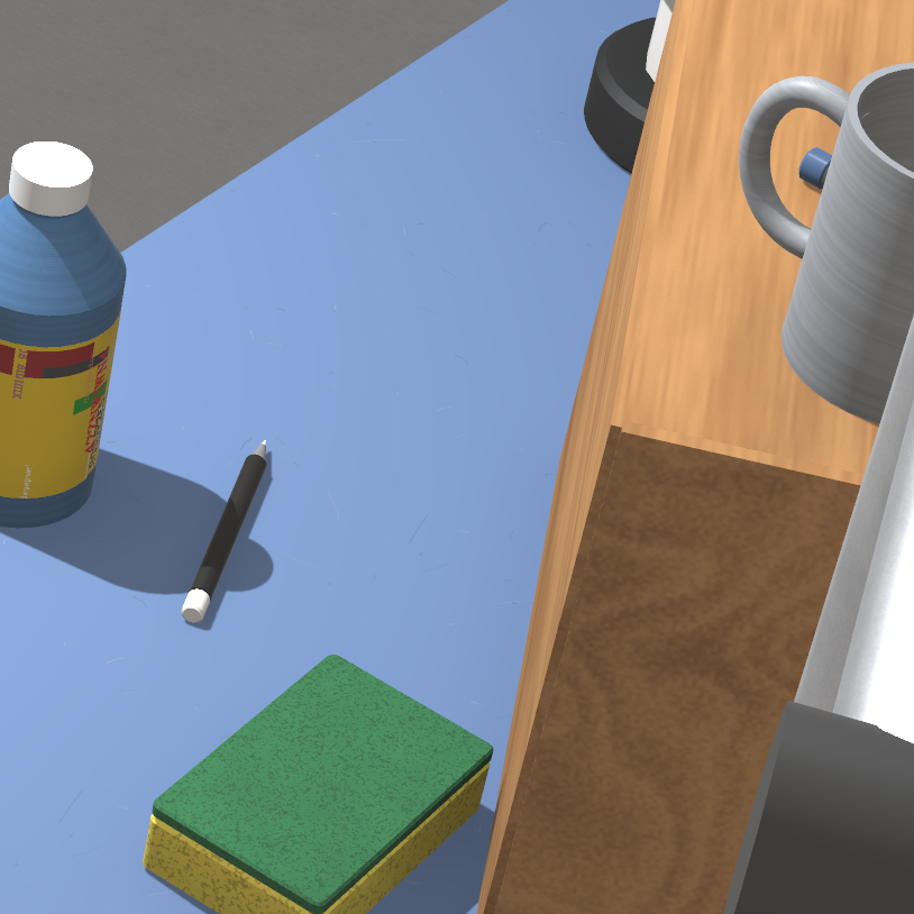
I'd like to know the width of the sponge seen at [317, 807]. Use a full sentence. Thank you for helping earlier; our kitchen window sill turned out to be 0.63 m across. The physical width of the sponge seen at [317, 807] comes out to 0.08 m.
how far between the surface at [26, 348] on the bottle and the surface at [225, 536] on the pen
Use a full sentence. Taking depth into account, the surface at [26, 348] on the bottle and the surface at [225, 536] on the pen are 0.12 m apart.
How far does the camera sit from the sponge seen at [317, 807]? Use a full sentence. The depth of the sponge seen at [317, 807] is 1.4 m.
